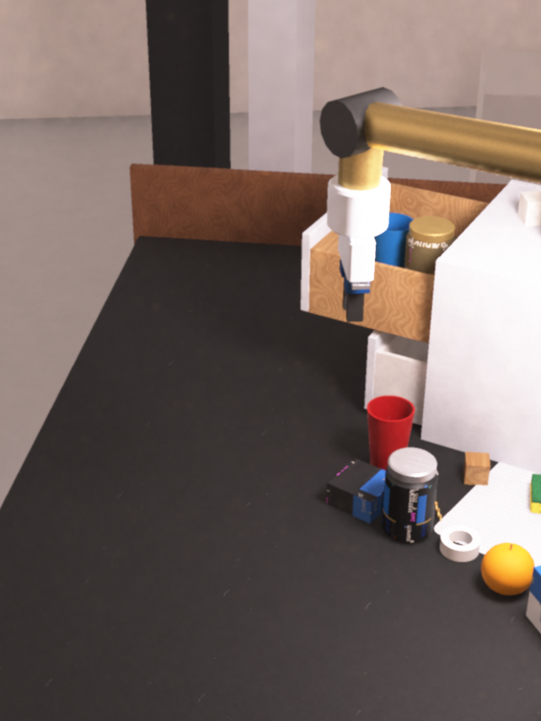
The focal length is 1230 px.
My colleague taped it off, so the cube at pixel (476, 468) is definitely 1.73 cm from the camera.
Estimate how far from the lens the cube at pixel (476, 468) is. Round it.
About 1.73 m, going by the photo. Is 1.73 cm a typo?
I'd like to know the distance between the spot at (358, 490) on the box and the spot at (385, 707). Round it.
0.36 m
